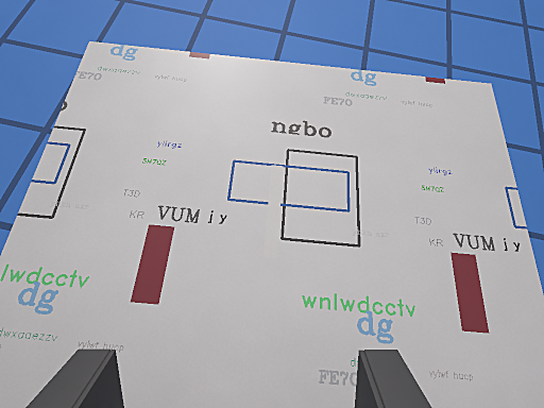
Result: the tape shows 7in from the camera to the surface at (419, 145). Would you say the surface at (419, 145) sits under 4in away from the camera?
nope

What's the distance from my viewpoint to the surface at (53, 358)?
The camera is 5in from the surface at (53, 358).

